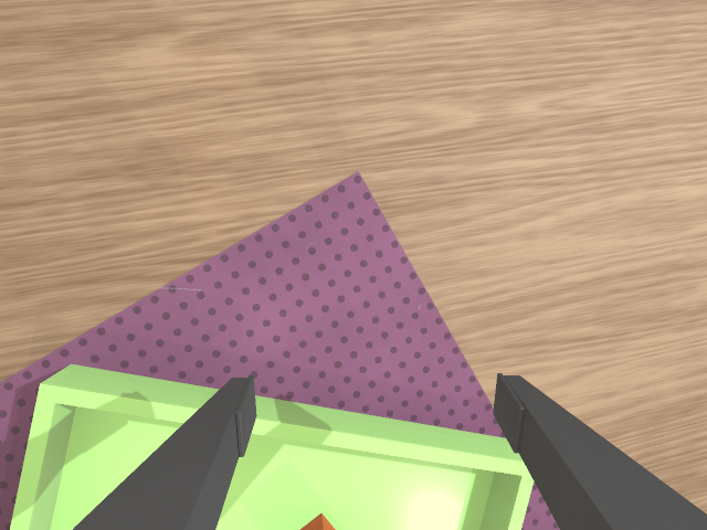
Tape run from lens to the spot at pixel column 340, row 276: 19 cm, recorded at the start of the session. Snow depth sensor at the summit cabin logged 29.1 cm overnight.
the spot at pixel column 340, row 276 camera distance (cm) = 19
